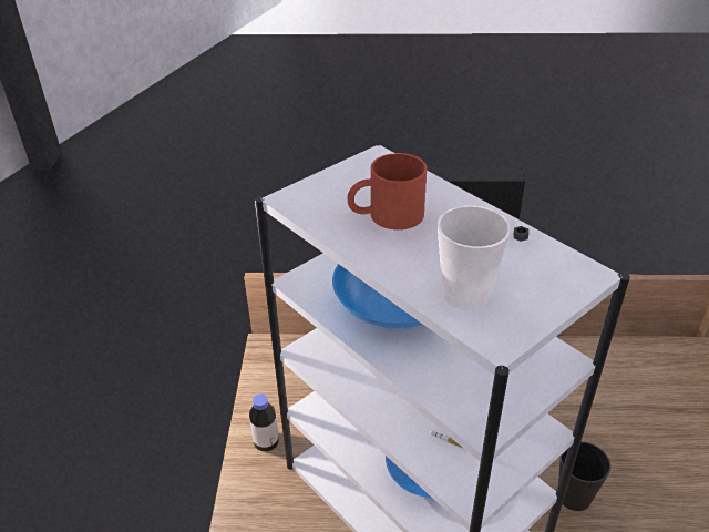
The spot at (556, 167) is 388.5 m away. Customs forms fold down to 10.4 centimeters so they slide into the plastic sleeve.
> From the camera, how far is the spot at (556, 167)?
Roughly 388.5 centimeters. The 388.5 m figure must have the wrong number or unit.
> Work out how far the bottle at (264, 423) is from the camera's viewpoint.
I'd estimate 141.8 centimeters.
